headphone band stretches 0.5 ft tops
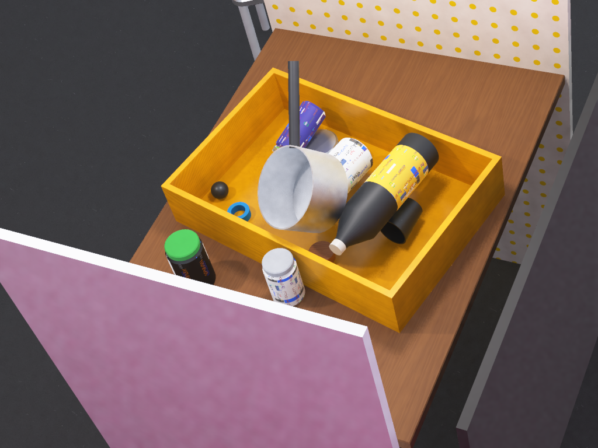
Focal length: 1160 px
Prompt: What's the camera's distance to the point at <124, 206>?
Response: 12.2 ft

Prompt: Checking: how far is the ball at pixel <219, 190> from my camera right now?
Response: 8.4 ft

